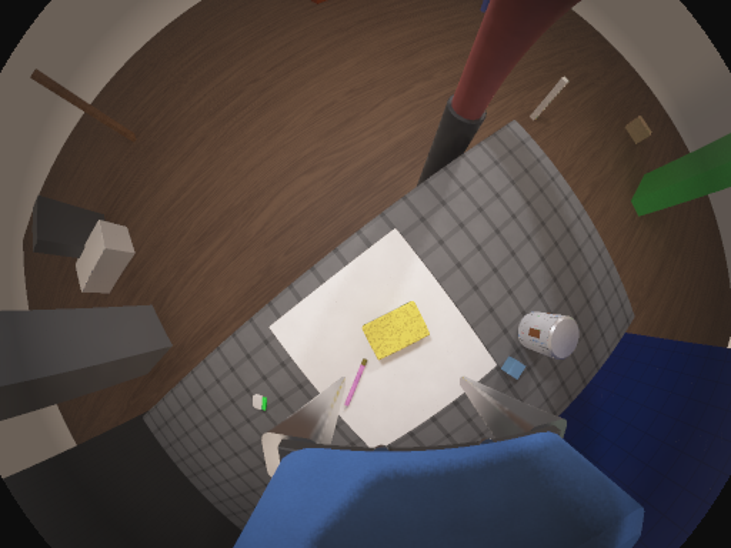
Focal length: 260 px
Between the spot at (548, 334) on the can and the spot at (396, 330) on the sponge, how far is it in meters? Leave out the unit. 0.256
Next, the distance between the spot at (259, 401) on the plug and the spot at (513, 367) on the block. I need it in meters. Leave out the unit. 0.494
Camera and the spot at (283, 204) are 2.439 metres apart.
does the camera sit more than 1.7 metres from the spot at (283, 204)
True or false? true
